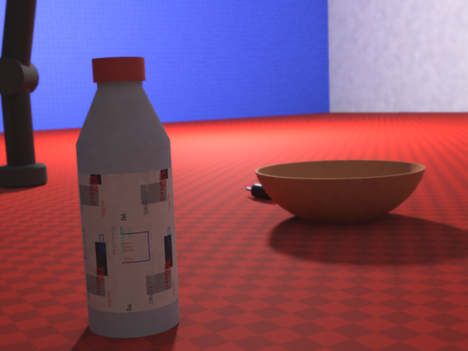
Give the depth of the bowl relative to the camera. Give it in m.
0.619
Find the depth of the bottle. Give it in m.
0.358
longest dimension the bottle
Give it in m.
0.157
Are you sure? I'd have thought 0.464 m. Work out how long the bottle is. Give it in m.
0.157
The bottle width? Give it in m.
0.053
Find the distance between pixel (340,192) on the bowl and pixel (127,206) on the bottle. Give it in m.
0.309
